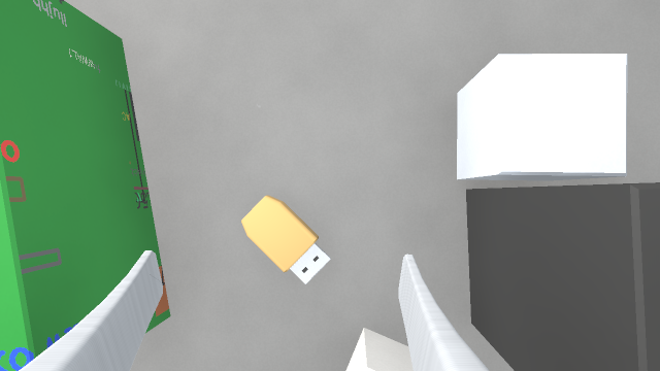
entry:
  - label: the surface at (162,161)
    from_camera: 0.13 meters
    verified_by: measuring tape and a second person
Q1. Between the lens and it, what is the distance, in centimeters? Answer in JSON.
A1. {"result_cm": 13}

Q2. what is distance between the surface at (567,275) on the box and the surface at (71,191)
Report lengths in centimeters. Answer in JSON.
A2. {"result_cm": 10.2}

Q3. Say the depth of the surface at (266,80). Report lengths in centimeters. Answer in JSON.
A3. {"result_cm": 12.9}

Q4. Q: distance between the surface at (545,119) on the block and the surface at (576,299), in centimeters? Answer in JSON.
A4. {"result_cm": 4.1}

